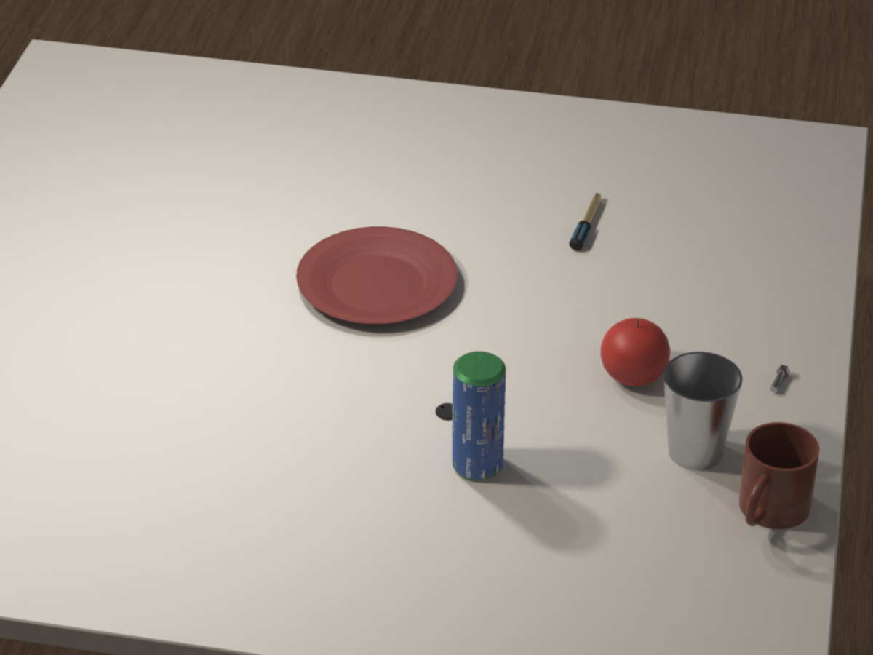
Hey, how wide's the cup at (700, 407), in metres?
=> 0.07 m
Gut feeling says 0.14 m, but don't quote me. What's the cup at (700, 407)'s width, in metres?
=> 0.07 m
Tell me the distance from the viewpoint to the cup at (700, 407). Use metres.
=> 2.21 m
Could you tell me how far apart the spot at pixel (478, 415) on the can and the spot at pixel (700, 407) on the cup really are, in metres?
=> 0.22 m
